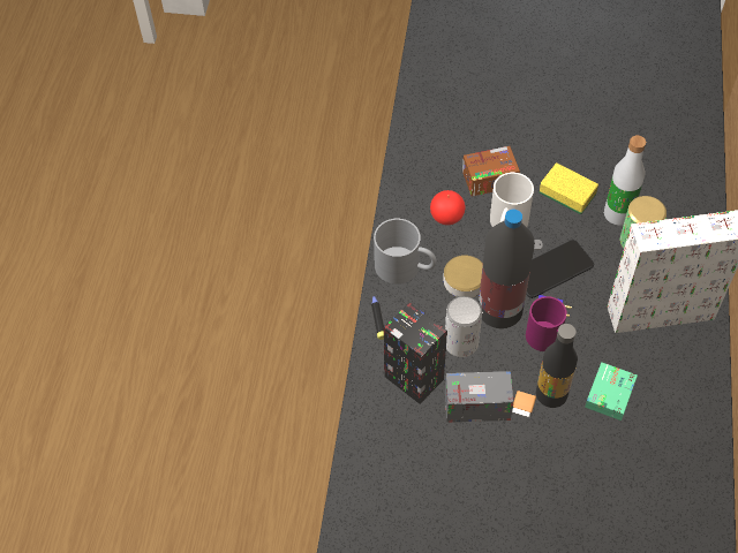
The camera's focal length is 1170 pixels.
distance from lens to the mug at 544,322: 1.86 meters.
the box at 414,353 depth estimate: 1.67 meters
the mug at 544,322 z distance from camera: 1.86 meters
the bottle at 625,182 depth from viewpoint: 1.87 meters
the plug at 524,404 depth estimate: 1.78 meters
